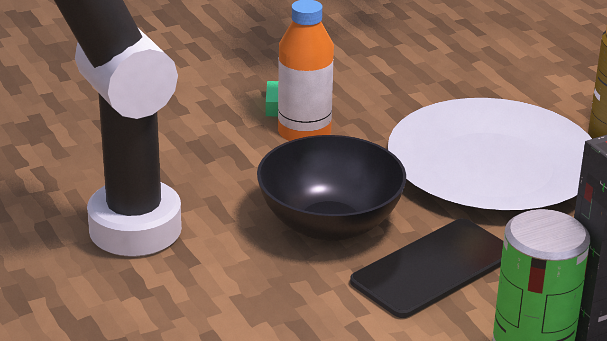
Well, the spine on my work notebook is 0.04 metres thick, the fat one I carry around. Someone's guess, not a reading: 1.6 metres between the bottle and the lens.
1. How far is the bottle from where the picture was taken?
1.39 metres
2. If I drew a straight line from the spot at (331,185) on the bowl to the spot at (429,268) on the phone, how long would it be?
0.15 metres
